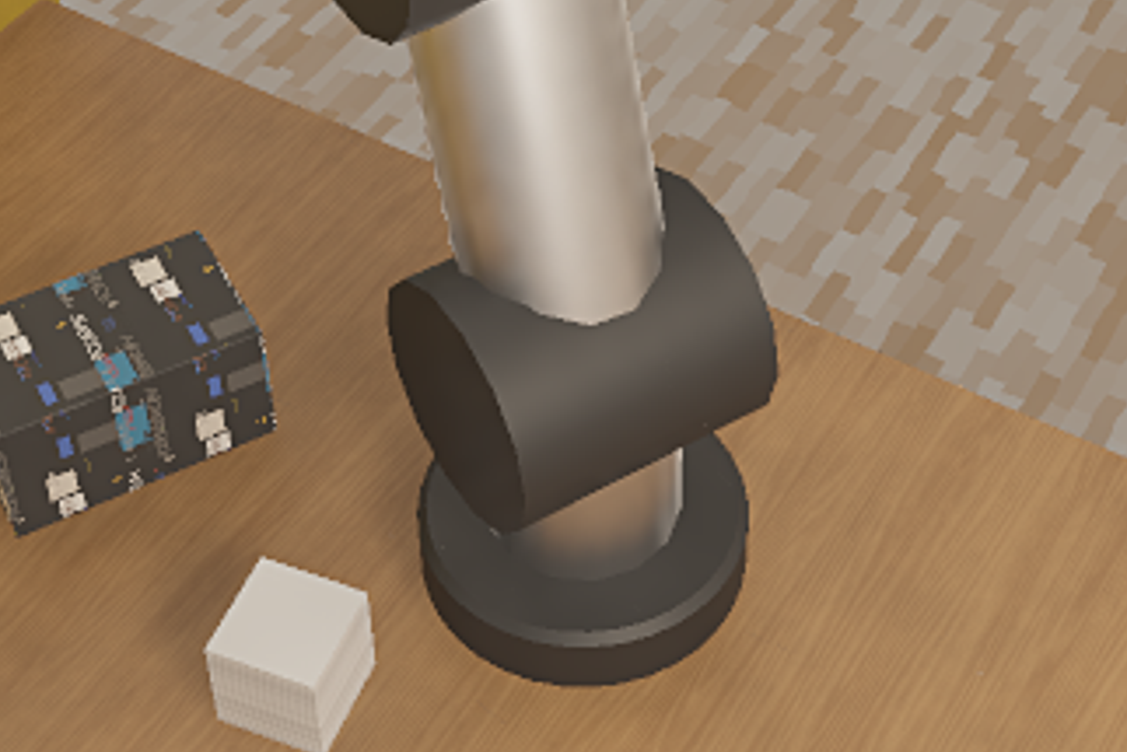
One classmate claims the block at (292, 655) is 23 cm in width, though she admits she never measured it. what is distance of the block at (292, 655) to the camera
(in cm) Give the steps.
Real size ~ 6.2 cm
Endpoints: (217, 629), (362, 681)
Size in pixels = sqrt((362 - 217)**2 + (681 - 629)**2) = 154 px
Focal length ~ 2280 px
Distance from the camera = focal length * real size / size in pixels = 2280 * 6.2 / 154 = 91.8 cm
